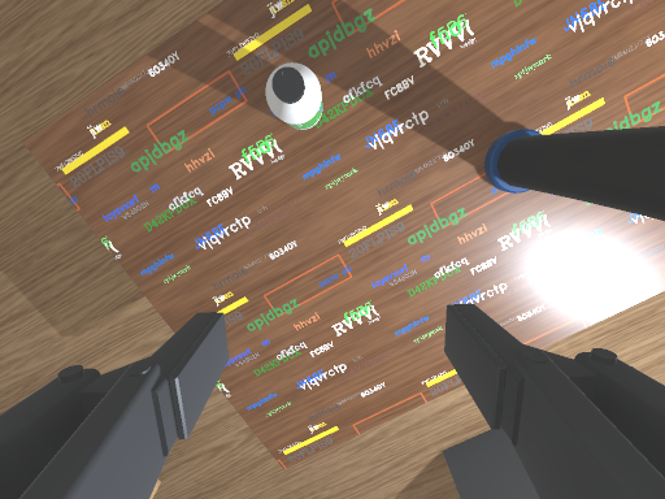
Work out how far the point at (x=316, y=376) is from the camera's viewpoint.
Depth: 603 mm.
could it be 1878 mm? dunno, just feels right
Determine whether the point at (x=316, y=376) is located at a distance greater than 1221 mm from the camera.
No.
